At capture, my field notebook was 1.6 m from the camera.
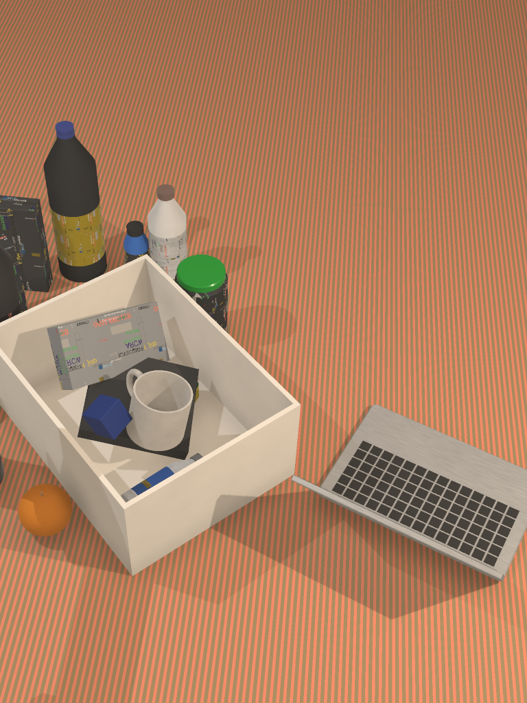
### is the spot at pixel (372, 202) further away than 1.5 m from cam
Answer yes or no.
Yes

